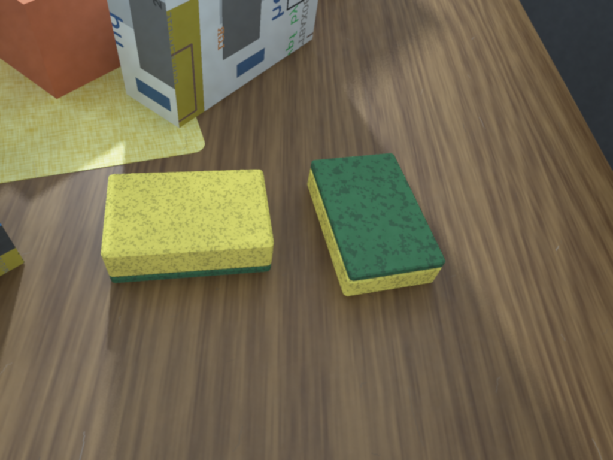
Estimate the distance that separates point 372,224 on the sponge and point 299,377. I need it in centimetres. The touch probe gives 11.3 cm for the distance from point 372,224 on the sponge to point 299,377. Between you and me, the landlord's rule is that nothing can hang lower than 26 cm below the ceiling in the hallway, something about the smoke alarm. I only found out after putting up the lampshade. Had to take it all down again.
11.3 cm
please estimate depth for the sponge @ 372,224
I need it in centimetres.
33.1 cm
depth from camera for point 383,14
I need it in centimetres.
55.6 cm
